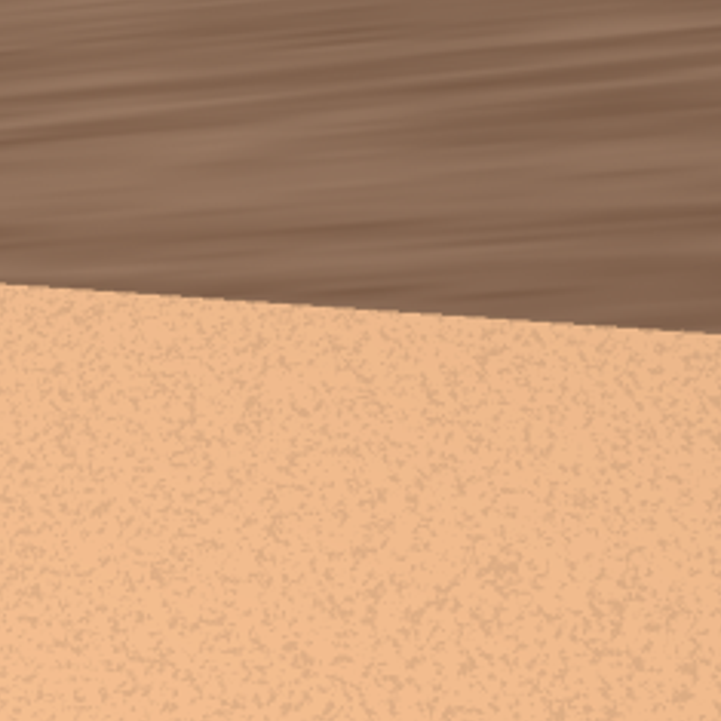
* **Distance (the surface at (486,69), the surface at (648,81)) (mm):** 31
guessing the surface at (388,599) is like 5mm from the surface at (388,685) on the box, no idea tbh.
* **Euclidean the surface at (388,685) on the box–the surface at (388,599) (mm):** 10
